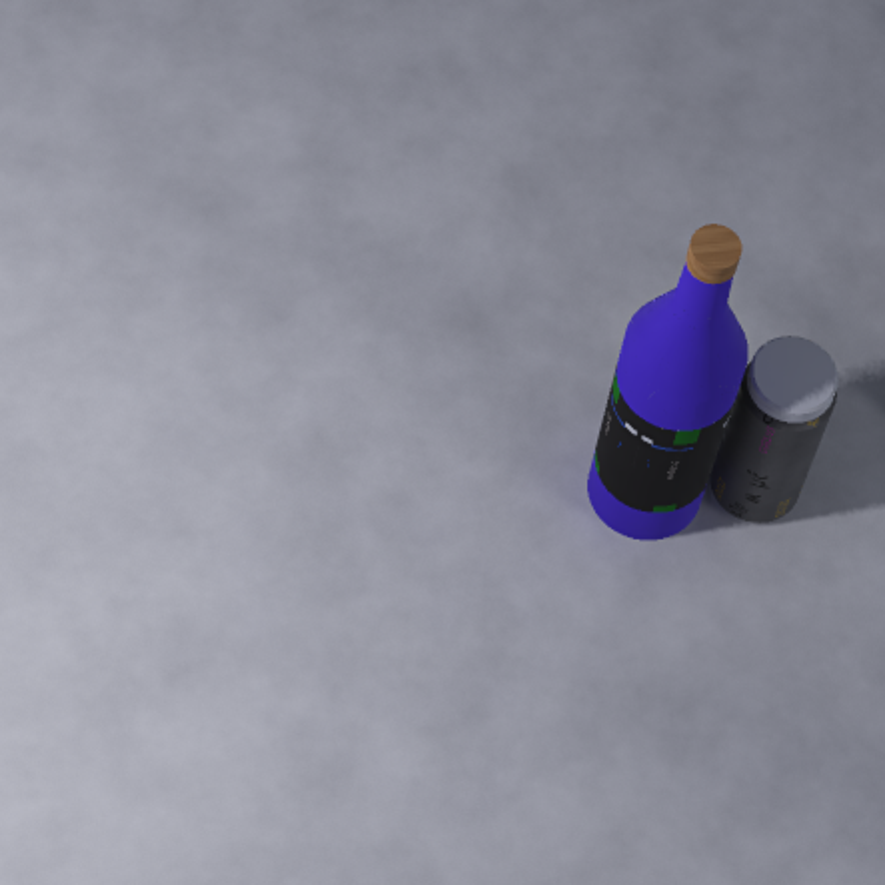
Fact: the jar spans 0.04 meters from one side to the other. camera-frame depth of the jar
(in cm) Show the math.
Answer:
Real size = 4.0 cm (from the question)
Edge pixels: (732, 415), (817, 444)
Size in pixels = √((817 - 732)² + (444 - 415)²) = 90 px
Focal length ≈ 2980 px
Distance from the camera = focal length · real size / size in pixels = 2980 · 4.0 / 90 = 132.4 cm
